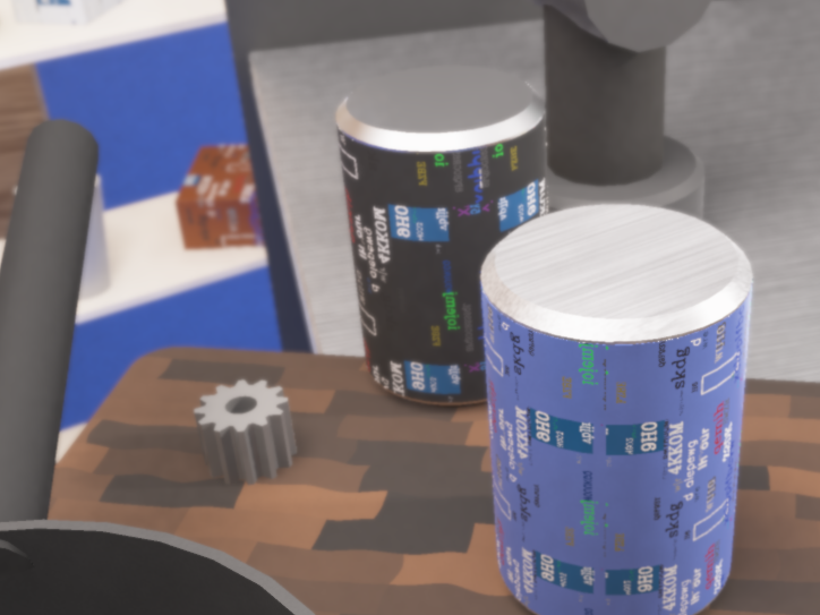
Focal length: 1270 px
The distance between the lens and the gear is 0.434 metres.
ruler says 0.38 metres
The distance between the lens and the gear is 0.38 metres.
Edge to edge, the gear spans 0.028 metres.
